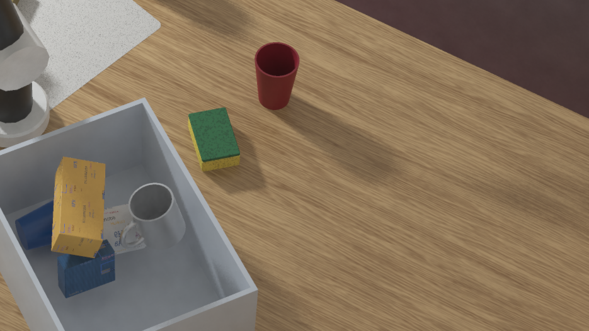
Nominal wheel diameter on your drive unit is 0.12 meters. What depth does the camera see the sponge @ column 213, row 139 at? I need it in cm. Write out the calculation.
Real size: about 6.9 cm
Edge pixels: (194, 145), (233, 133)
Size in the image = sqrt((233 - 194)^2 + (145 - 133)^2) = 41 px
Focal length: about 2420 px
Depth = focal length * real size / size in the image = 2420 * 6.9 / 41 = 407.3 cm
